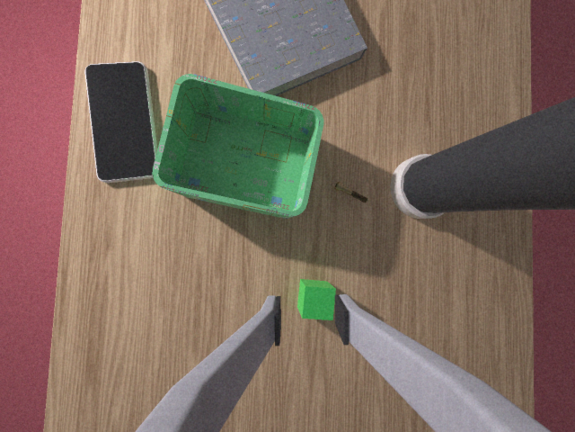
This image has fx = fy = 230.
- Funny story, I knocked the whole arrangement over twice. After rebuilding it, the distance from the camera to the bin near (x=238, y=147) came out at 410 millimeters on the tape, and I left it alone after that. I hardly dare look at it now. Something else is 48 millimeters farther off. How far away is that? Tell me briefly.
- That would be 458 millimeters.
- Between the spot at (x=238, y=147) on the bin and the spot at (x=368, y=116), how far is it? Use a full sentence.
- In the real scene, the spot at (x=238, y=147) on the bin and the spot at (x=368, y=116) are separated by 258 millimeters, point to point.
